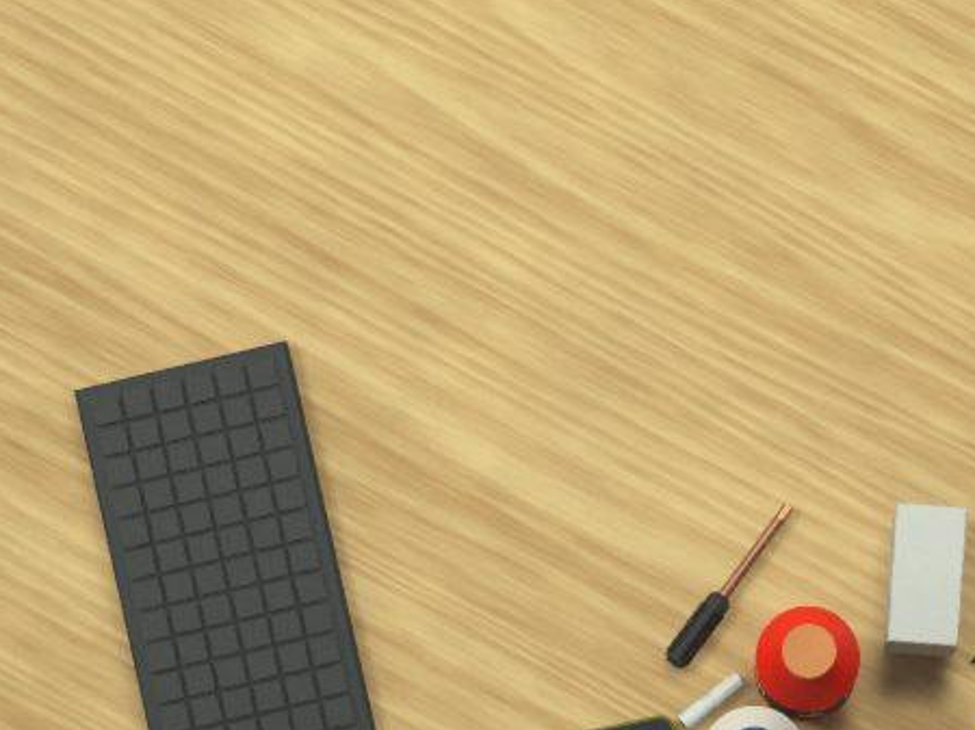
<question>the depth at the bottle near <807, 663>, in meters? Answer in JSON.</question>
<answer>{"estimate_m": 1.68}</answer>
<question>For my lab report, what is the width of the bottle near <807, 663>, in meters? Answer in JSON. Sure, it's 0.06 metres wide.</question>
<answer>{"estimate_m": 0.06}</answer>
